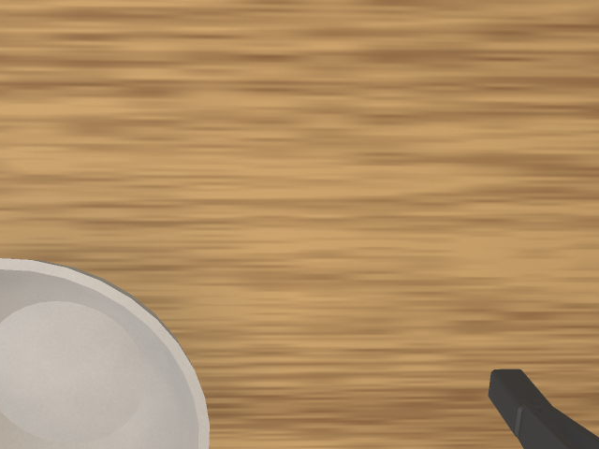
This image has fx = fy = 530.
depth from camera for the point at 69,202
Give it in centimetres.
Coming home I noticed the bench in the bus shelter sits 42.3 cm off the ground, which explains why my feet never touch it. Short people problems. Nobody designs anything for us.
The camera sees the point at 69,202 at a depth of 16 cm.

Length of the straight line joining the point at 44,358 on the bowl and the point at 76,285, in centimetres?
The distance from the point at 44,358 on the bowl to the point at 76,285 is 3.4 cm.

